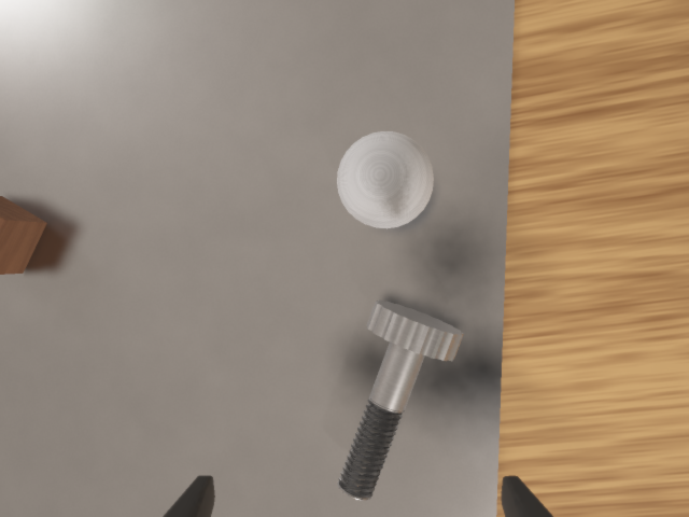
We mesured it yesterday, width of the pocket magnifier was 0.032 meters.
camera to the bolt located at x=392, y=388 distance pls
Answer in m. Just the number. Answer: 0.238
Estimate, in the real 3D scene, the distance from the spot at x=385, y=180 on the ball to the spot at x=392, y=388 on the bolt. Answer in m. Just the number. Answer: 0.083
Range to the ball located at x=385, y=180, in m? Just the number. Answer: 0.224
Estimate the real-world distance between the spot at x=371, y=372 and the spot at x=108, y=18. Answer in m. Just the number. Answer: 0.211
